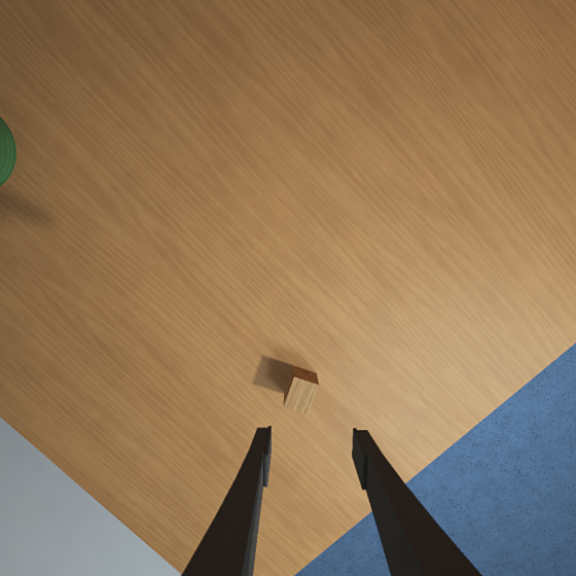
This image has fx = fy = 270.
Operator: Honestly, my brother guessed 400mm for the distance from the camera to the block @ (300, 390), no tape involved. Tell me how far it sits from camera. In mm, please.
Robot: 287mm
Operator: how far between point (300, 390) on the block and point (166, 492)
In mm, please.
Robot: 223mm
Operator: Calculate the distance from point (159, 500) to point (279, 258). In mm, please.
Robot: 332mm
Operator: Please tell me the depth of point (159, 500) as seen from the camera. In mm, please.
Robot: 337mm
